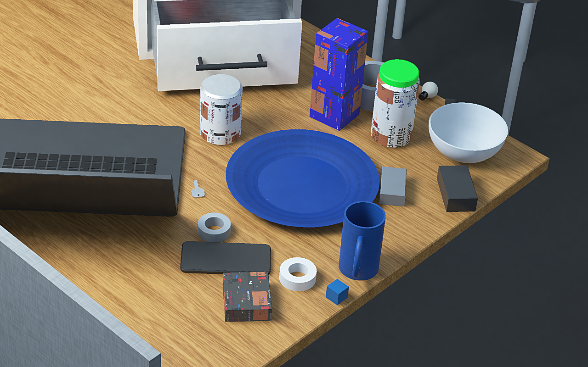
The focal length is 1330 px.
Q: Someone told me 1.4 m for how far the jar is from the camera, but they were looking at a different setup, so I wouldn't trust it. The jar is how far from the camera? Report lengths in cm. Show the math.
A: Real size ≈ 16.2 cm
Endpoints: (388, 147), (401, 59)
Size in pixels = sqrt((401 - 388)^2 + (147 - 59)^2) = 89 px
Depth = focal length * real size / size in pixels = 1330 * 16.2 / 89 = 242.1 cm
